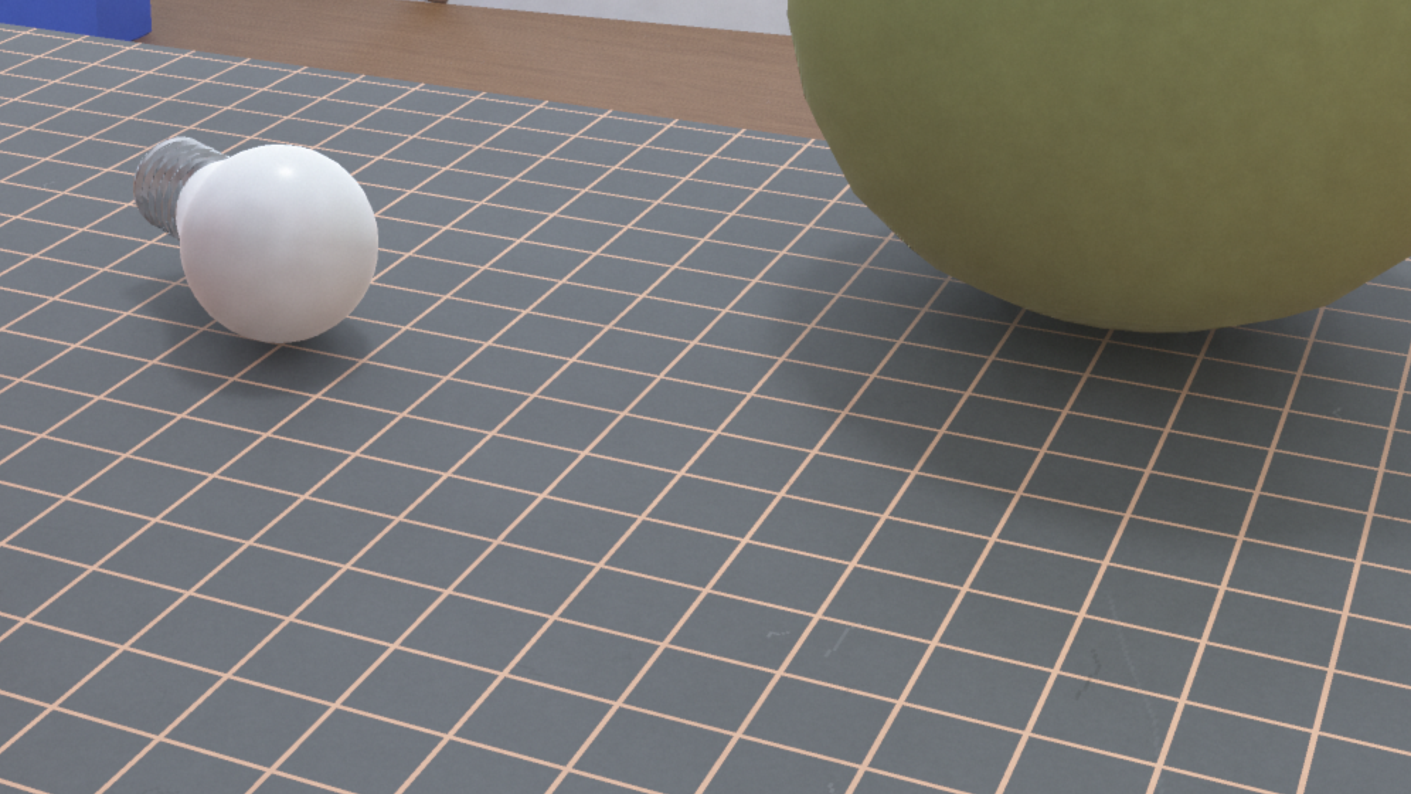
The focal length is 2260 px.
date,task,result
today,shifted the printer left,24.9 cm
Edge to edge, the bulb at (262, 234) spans 2.4 cm.
